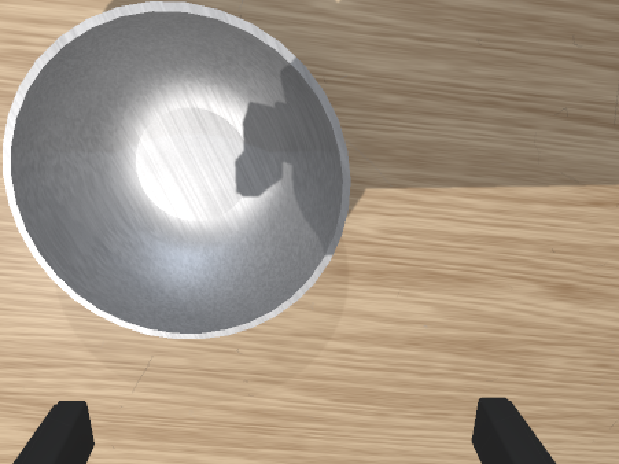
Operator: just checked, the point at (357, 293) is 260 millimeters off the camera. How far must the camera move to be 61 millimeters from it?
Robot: 199 millimeters.
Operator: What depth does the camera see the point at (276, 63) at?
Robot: 193 millimeters.
